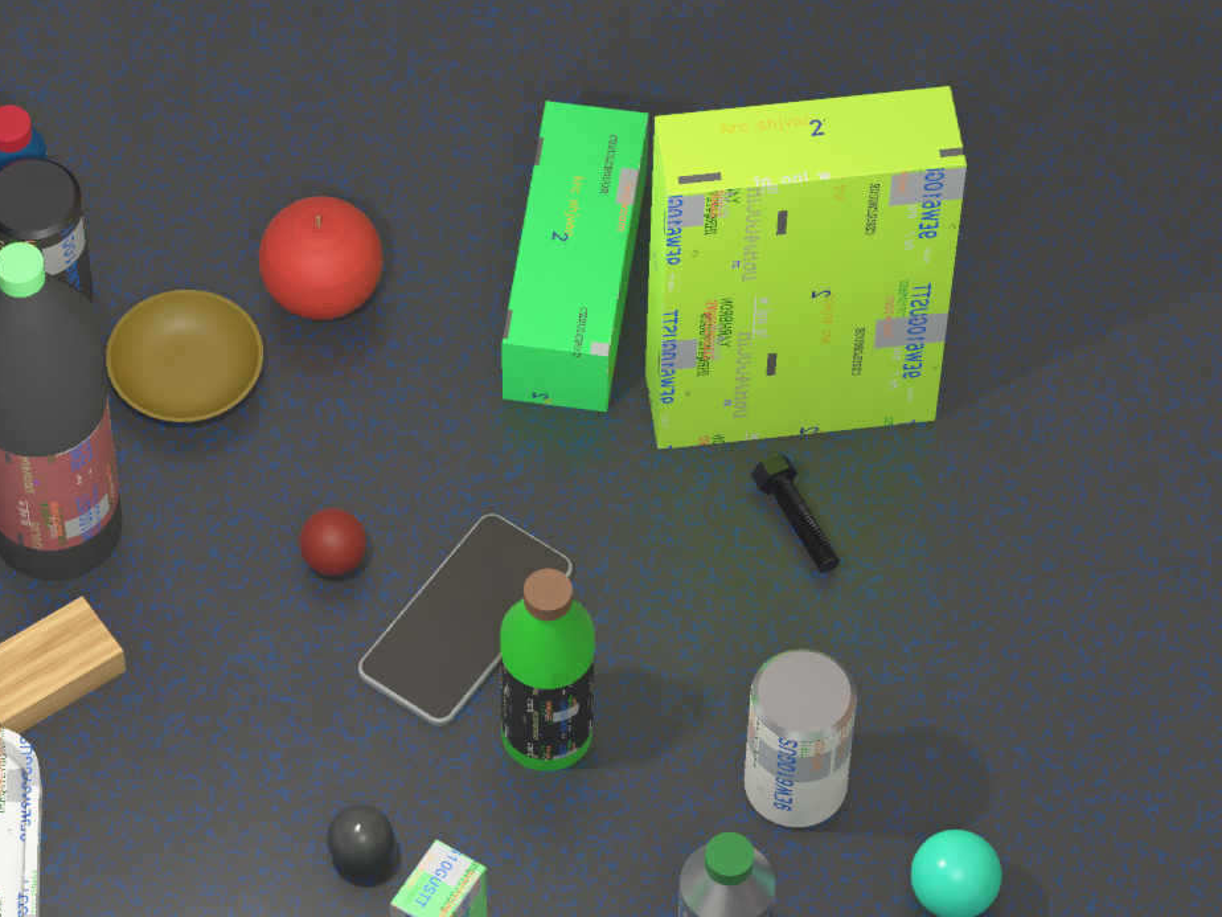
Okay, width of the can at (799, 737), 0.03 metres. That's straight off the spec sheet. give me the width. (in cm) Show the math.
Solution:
True size = 3.0 cm, as given
There's nothing to calculate: the width is 3.0 cm.
